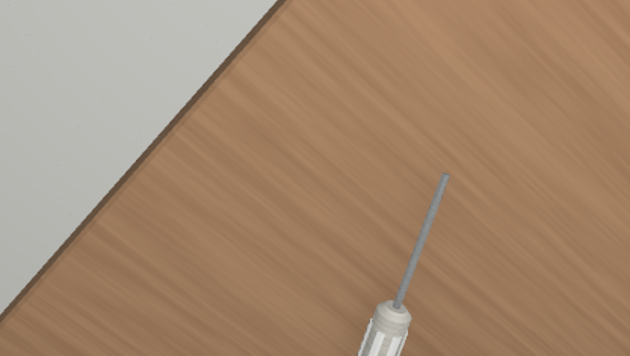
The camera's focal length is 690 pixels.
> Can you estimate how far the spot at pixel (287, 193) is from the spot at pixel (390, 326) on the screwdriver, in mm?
roughly 72 millimetres
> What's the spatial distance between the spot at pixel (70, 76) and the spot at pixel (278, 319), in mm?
Just about 978 millimetres.
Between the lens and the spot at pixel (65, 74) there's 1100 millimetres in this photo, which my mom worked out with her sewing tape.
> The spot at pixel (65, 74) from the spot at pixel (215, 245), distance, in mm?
921 millimetres
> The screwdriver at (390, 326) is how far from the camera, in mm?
That's 279 millimetres.
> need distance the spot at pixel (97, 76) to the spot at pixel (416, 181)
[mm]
It comes to 937 millimetres.
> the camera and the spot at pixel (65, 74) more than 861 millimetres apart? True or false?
True.
